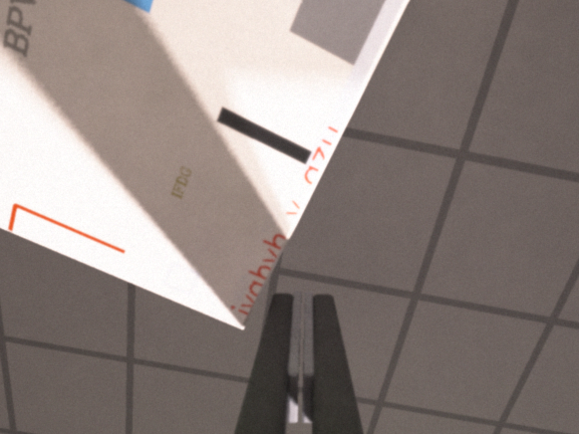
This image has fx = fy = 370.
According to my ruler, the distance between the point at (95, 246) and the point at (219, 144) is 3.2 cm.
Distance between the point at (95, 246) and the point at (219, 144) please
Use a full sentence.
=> Measured in 3D, the distance from the point at (95, 246) to the point at (219, 144) is 3.2 cm.
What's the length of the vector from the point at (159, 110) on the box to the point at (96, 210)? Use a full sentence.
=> A string stretched from the point at (159, 110) on the box to the point at (96, 210) would measure 2.3 cm.
